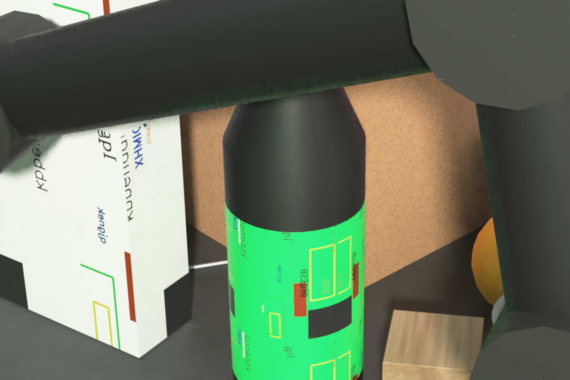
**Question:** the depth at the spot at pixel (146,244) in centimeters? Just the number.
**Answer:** 84.9

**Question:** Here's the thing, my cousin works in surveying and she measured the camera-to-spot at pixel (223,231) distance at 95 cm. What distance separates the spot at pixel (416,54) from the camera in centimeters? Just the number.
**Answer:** 48.7

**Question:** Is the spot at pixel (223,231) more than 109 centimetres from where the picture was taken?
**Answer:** No.

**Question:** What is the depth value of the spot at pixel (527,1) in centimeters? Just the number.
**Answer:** 43.5

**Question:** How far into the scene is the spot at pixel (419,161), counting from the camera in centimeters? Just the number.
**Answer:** 89.7

